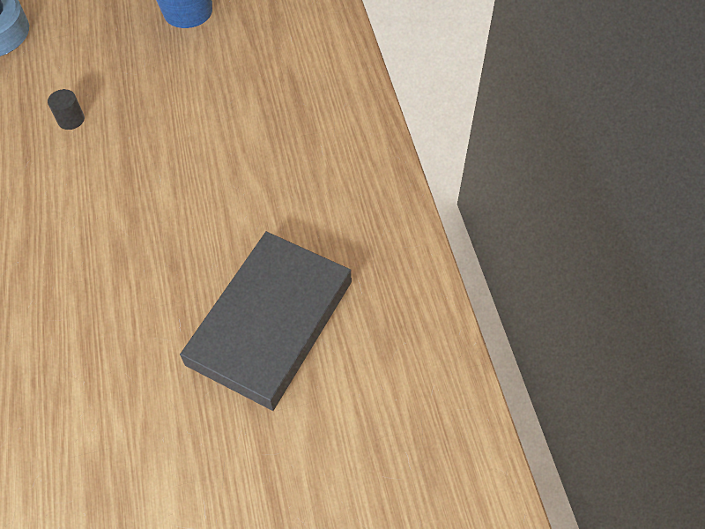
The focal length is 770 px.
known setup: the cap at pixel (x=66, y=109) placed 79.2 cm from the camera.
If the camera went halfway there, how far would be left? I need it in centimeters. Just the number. 39.6
